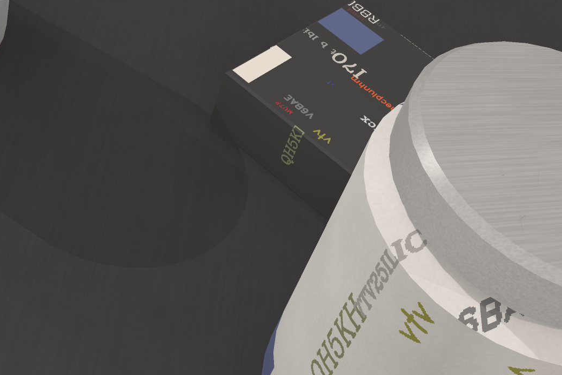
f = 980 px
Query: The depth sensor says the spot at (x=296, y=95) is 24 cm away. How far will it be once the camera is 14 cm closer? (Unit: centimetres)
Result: 10 cm
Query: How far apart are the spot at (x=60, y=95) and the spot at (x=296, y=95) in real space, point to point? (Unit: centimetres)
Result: 6 cm
